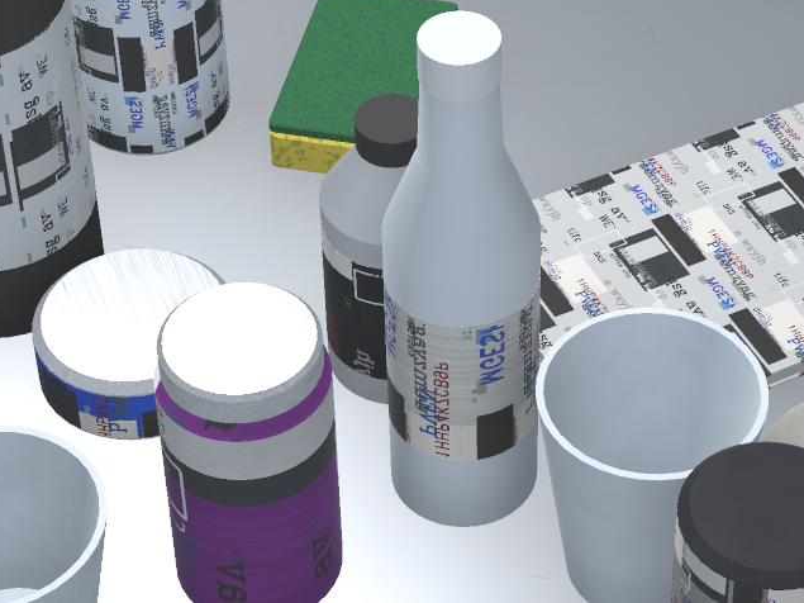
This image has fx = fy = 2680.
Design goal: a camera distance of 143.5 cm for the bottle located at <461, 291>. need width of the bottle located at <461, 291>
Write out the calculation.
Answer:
Distance from the camera ≈ 100.1 cm
Endpoints: (384, 269), (540, 269)
Size in the image = 540 - 384 = 156 px
Actual size = distance from the camera × size in the image / focal length = 100.1 × 156 / 2680 = 5.8 cm
